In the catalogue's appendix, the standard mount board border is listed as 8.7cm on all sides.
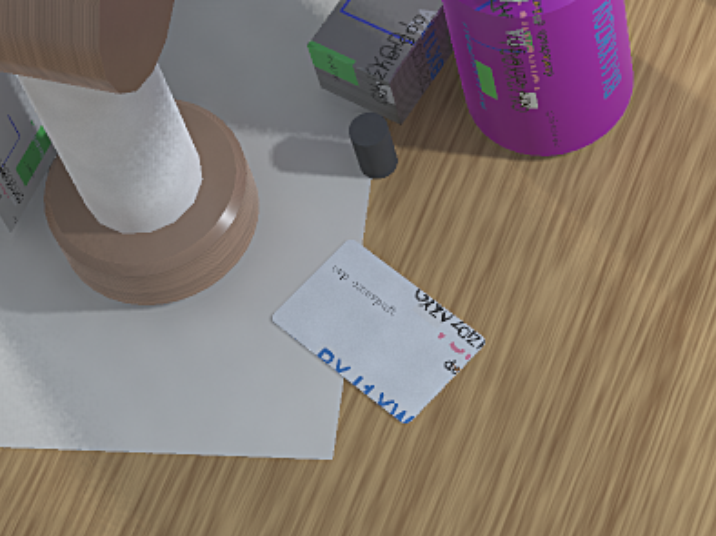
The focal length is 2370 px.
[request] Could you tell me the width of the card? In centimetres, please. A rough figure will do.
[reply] Approximately 5cm.
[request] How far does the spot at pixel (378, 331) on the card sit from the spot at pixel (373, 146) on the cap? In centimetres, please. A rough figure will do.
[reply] Approximately 9cm.
